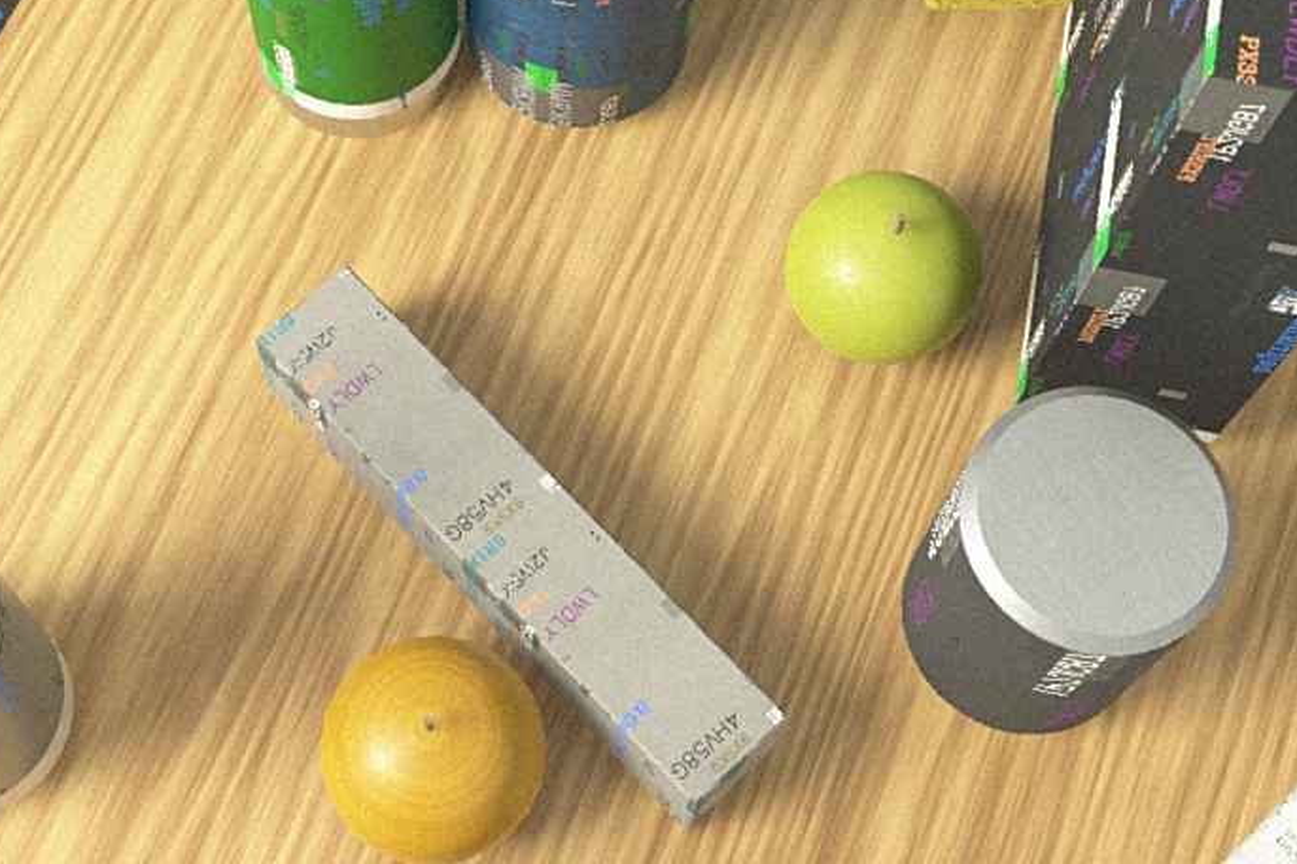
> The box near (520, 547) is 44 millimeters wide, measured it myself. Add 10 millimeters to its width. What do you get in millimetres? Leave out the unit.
54
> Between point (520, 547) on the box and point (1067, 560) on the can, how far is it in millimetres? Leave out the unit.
160
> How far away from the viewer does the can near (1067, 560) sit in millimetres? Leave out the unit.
592
